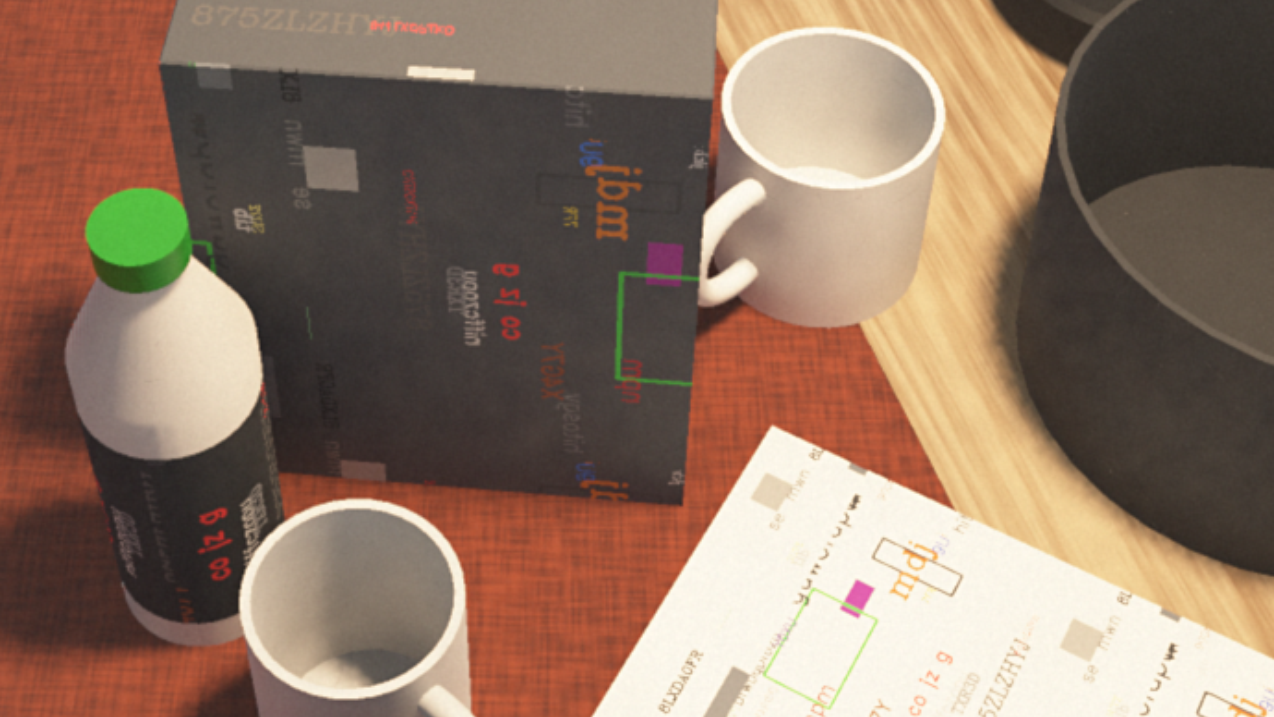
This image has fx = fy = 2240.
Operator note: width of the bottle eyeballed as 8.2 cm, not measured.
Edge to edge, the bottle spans 5.7 cm.
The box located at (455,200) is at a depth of 70.3 cm.
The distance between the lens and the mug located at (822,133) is 90.1 cm.
